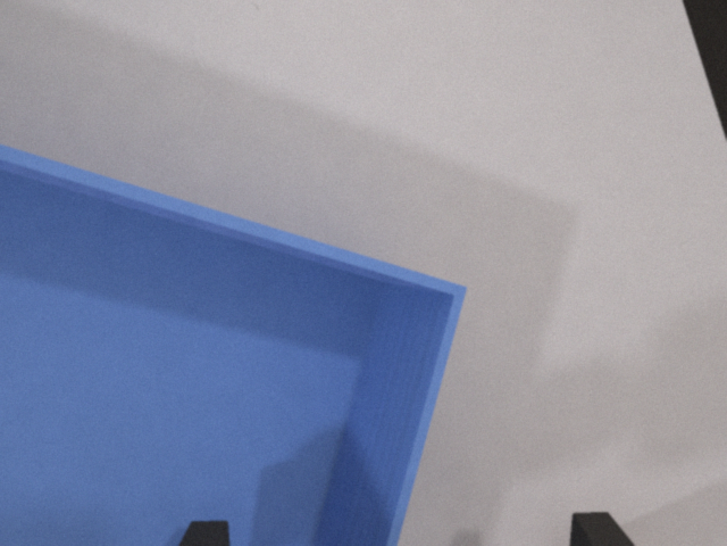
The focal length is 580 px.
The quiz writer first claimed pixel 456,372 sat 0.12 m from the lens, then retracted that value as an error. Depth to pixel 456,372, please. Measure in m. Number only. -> 0.158
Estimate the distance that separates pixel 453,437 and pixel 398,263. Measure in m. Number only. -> 0.051
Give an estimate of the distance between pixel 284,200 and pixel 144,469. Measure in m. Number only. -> 0.069
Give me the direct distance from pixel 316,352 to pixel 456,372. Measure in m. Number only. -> 0.041
